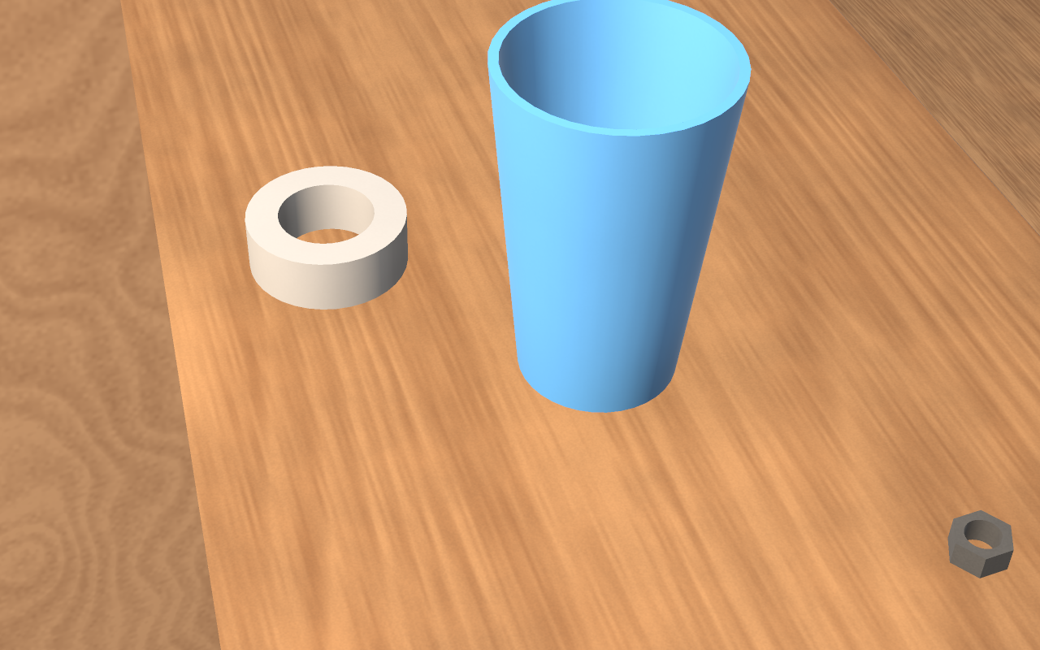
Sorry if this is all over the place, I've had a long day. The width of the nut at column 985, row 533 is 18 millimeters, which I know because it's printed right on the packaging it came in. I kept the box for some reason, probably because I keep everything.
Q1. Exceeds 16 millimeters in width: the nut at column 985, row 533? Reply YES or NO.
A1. YES

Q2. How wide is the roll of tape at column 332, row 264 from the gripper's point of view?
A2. 53 millimeters

